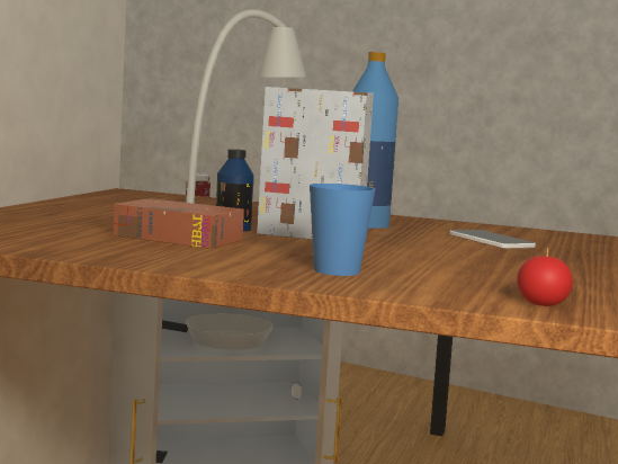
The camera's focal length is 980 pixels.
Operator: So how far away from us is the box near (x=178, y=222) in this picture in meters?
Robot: 1.44
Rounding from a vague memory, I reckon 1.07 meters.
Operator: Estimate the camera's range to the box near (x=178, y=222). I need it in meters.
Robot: 1.44
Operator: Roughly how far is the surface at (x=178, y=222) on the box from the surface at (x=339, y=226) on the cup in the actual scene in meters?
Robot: 0.29
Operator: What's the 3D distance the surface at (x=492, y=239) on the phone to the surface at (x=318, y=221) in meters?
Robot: 0.48
